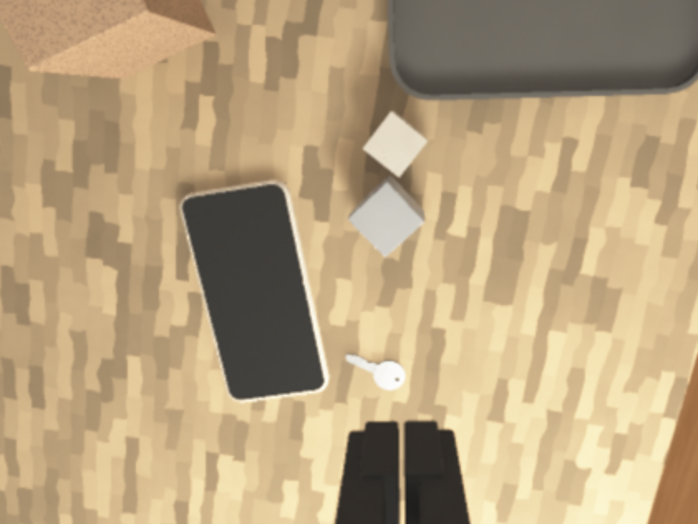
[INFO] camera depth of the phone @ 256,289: 0.413 m
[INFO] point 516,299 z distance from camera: 0.399 m
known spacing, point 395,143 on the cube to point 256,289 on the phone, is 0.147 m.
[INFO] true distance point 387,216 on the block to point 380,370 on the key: 0.128 m
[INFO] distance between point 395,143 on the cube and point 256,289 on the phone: 0.147 m
